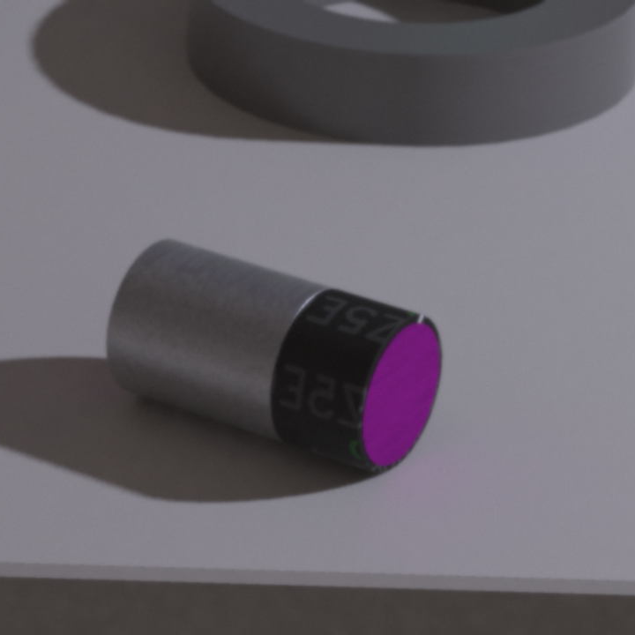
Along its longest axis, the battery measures 6.8 cm.
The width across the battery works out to 3.2 cm.
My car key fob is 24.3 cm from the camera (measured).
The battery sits 73.3 cm from the camera.
